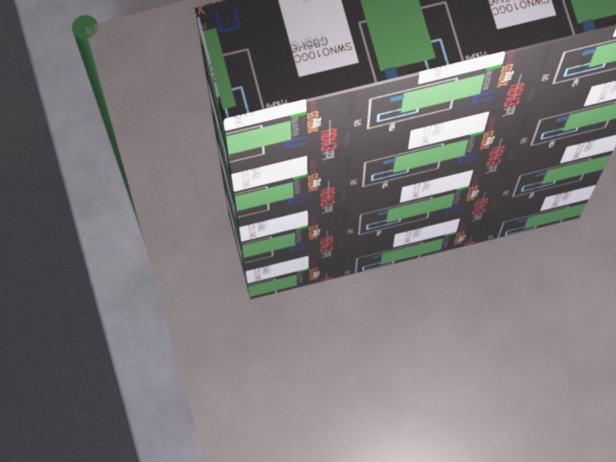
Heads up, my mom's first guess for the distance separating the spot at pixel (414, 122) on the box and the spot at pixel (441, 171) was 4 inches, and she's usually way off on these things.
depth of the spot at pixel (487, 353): 40 inches.
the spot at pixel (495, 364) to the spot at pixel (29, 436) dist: 56 inches.
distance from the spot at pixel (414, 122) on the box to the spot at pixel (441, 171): 3 inches.
